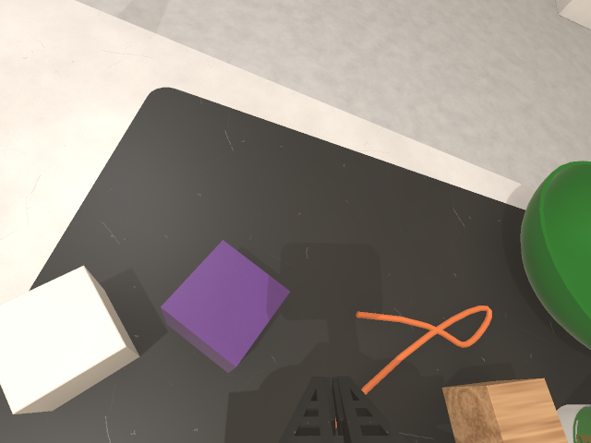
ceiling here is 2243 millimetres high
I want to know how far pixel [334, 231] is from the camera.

Approximately 241 millimetres.

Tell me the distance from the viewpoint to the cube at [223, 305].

It's 159 millimetres away.

